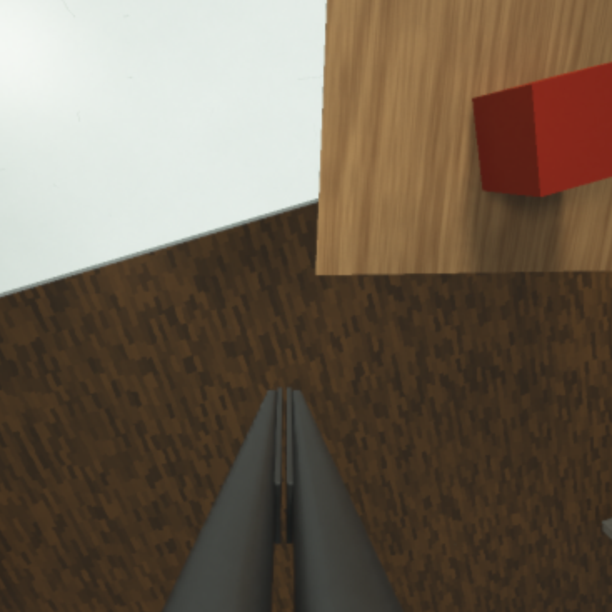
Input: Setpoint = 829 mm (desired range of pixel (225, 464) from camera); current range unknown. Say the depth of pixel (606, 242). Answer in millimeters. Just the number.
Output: 265
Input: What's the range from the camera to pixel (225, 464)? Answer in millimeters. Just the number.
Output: 1126
